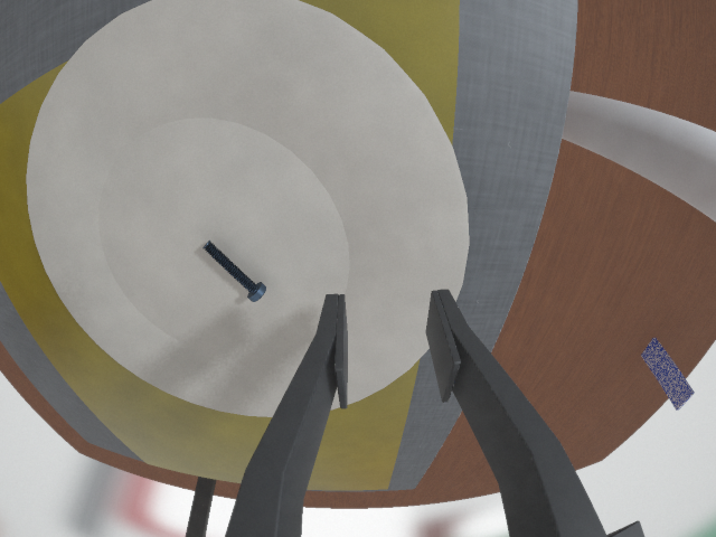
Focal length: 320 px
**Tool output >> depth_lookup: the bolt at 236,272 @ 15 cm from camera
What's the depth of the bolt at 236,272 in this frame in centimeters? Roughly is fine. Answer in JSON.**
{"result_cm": 15}

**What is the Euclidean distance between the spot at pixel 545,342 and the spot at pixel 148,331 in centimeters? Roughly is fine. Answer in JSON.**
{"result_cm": 186}

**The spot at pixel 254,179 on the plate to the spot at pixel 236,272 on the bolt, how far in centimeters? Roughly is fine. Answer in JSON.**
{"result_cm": 5}

